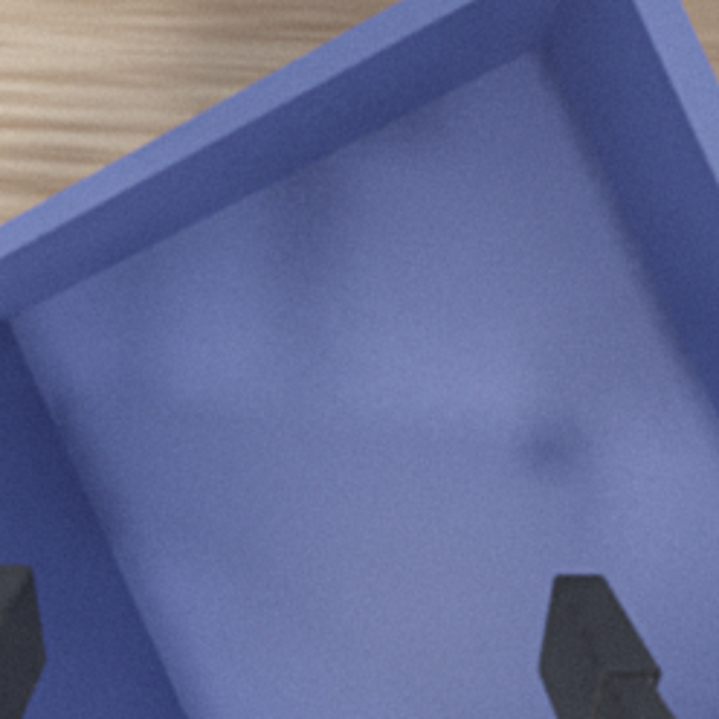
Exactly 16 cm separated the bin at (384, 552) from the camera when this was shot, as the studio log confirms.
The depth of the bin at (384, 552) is 16 cm.
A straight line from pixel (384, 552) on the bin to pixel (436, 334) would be 5 cm long.
